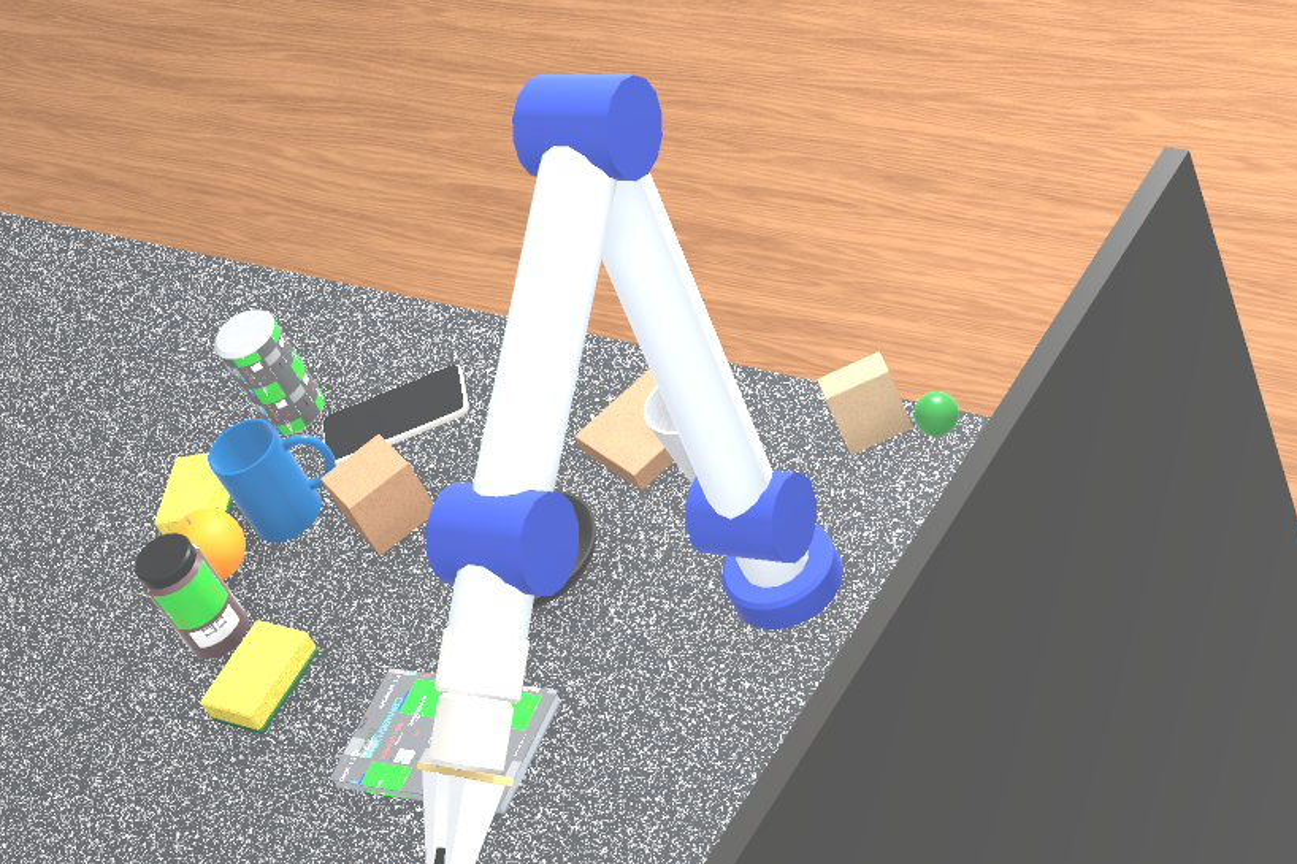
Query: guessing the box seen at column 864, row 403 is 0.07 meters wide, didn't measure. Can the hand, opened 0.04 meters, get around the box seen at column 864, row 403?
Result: no
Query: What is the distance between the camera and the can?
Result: 2.68 meters
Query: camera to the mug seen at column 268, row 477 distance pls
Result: 2.59 meters
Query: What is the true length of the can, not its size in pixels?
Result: 0.13 meters
